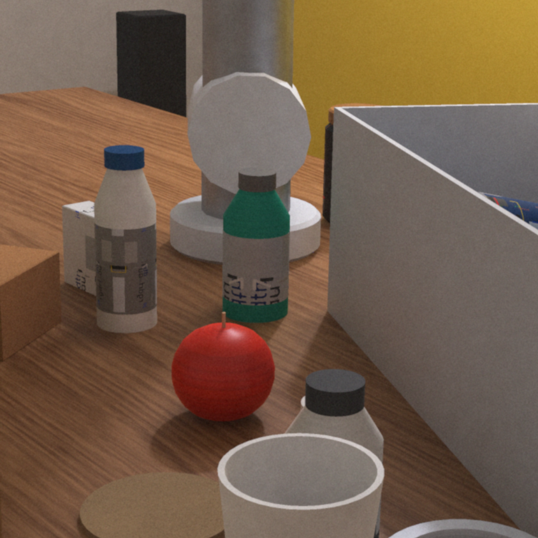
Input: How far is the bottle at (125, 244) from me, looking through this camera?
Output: 95.1 centimeters
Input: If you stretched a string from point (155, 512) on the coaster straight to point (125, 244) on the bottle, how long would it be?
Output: 30 centimeters
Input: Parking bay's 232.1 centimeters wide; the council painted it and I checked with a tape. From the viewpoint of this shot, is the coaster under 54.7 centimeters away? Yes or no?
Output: no
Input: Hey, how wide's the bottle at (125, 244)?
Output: 4.5 centimeters
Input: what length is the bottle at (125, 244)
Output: 14.4 centimeters
